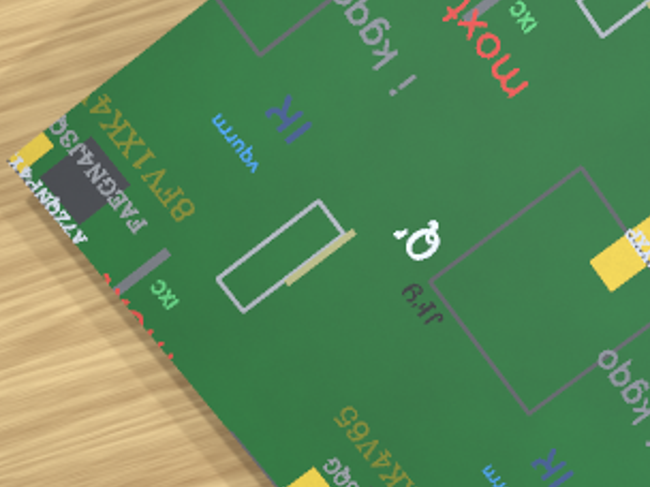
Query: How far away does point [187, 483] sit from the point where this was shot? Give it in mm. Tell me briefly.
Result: It's about 197 mm away.
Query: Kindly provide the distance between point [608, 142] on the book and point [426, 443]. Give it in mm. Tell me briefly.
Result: Around 88 mm, point to point.
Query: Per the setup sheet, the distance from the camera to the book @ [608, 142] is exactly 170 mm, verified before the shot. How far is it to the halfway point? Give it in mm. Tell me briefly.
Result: It works out to 85 mm.
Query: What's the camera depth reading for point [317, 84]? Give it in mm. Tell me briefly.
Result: That's 177 mm.
